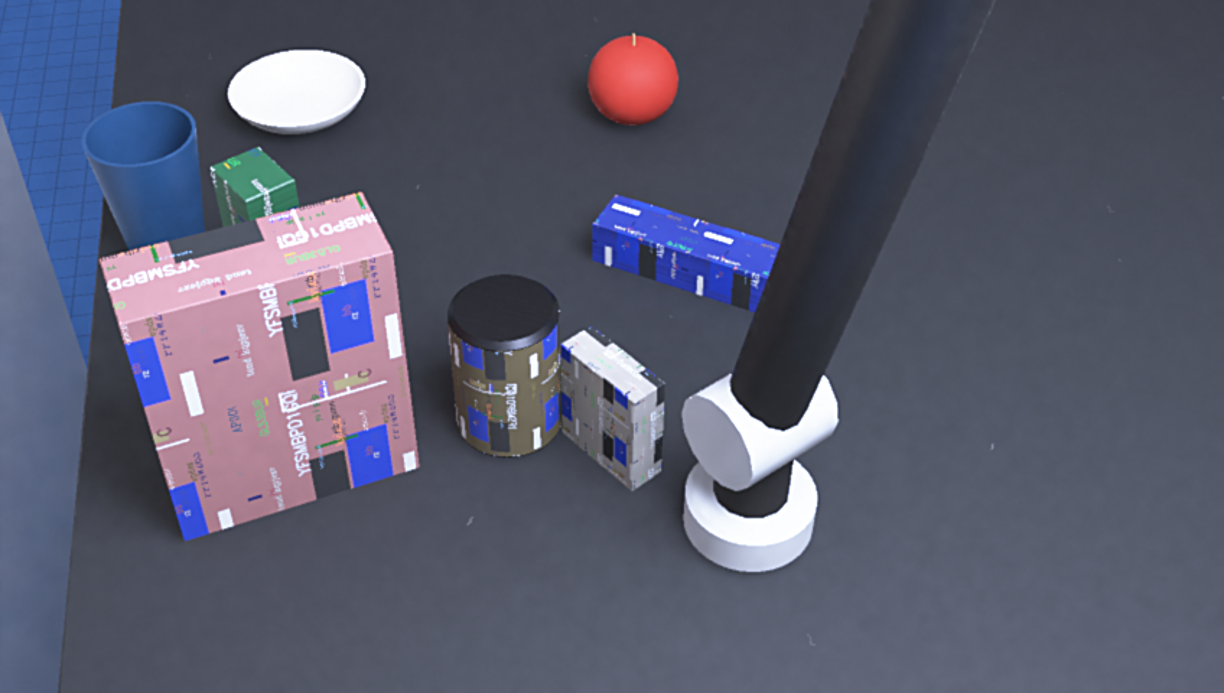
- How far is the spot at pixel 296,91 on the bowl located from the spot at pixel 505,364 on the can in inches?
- 19.7 inches
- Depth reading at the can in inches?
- 37.5 inches
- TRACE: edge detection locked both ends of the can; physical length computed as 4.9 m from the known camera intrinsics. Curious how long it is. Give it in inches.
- 4.9 m can't be right. It looks like about 4.9 inches.
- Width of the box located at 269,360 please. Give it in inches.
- 6.3 inches
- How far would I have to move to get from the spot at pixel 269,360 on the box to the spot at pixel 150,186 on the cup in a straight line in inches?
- 10.6 inches
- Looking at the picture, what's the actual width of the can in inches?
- 2.8 inches
